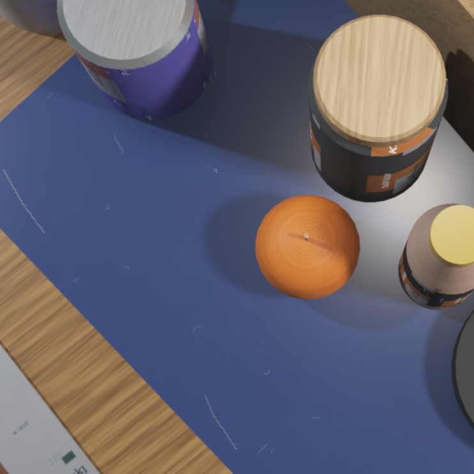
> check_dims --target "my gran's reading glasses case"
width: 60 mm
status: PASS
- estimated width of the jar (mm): 69
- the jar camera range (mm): 599
